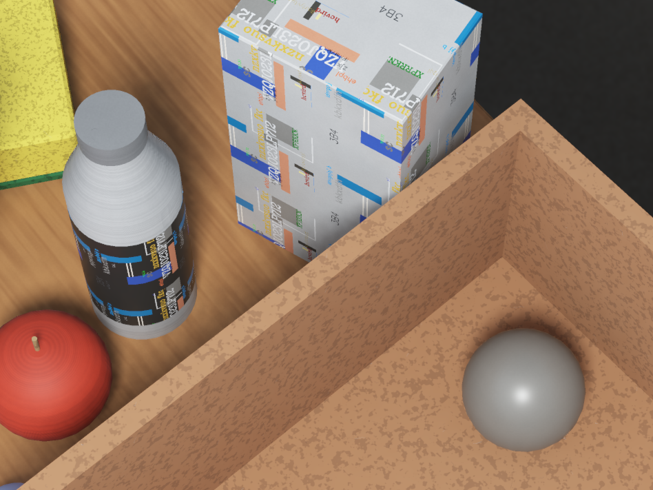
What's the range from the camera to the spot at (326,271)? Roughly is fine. Approximately 0.83m.
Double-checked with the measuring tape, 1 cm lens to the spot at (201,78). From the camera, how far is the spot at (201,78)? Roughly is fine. I think there's been a mix-up: it looks like 1.02m, not 1 cm.
